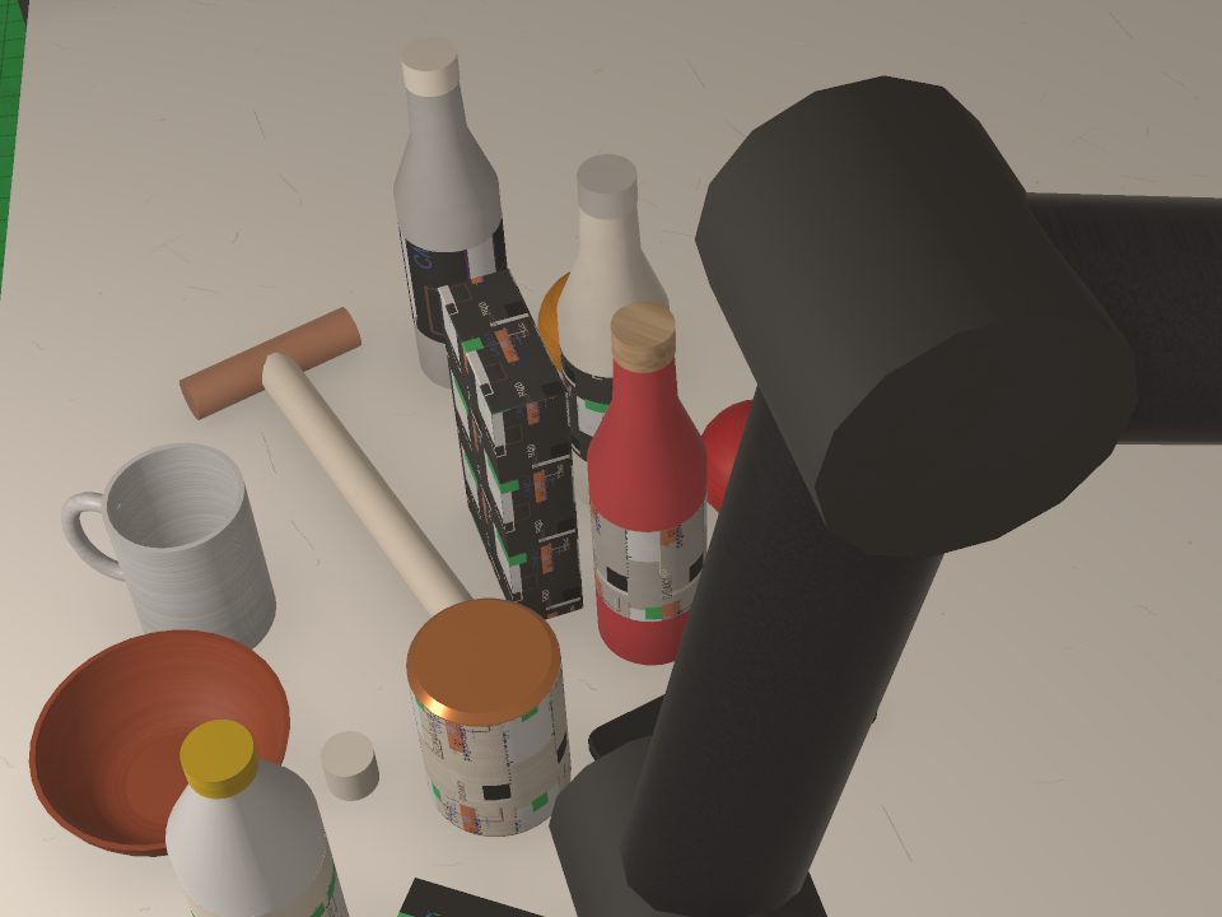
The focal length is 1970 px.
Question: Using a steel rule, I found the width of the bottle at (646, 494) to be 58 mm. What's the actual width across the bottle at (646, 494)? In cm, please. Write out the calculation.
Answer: True size = 5.8 cm (as stated)
Answer: 5.8 cm
